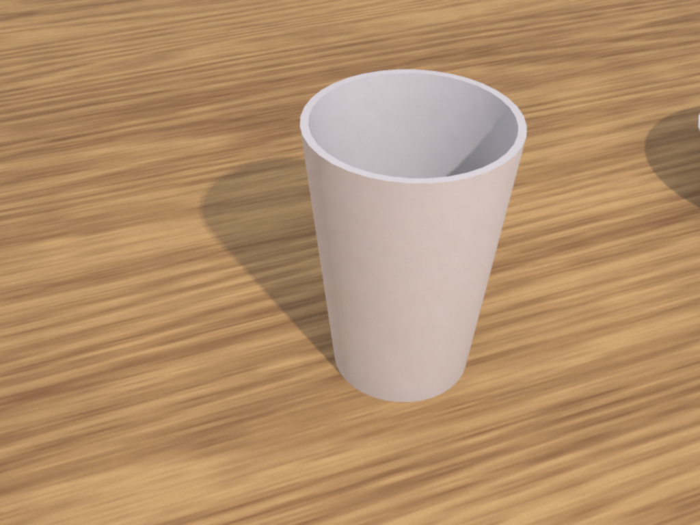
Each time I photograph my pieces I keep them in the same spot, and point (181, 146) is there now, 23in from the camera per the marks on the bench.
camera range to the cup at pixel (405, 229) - 14in
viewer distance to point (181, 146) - 23in
